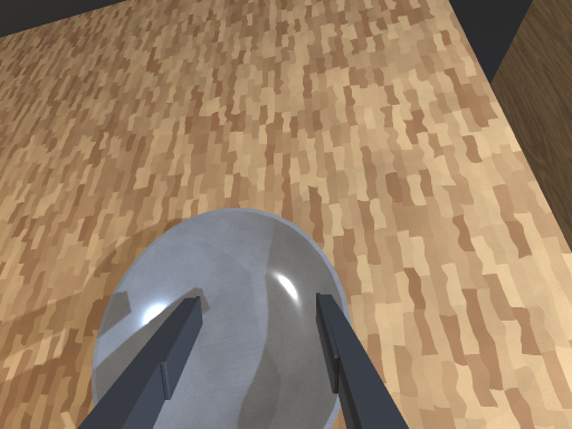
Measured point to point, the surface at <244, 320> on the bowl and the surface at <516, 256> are 20.8 cm apart.
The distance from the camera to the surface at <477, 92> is 26.9 cm.
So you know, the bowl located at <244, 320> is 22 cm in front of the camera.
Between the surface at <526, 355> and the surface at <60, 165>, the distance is 50.8 cm.
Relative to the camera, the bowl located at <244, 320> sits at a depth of 22 cm.
